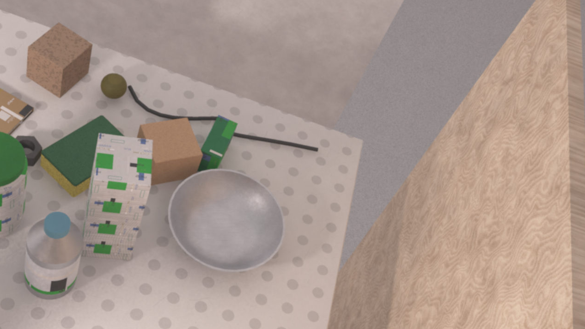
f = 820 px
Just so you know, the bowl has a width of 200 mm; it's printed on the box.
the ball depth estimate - 1487 mm.
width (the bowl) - 200 mm.
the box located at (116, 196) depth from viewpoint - 1188 mm.
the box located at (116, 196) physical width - 83 mm.
